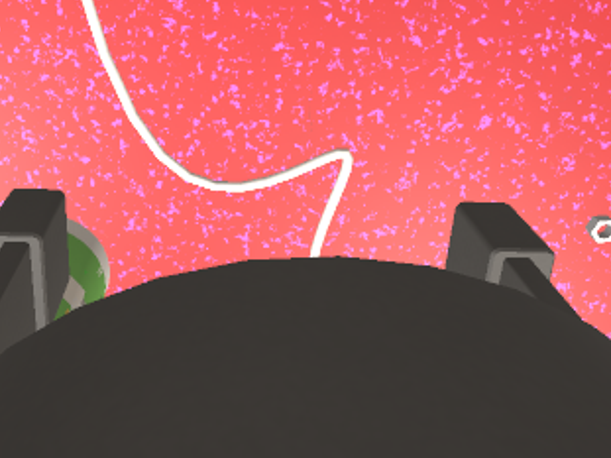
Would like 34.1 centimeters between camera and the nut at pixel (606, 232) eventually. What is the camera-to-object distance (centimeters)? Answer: 39.3
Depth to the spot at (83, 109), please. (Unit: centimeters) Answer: 33
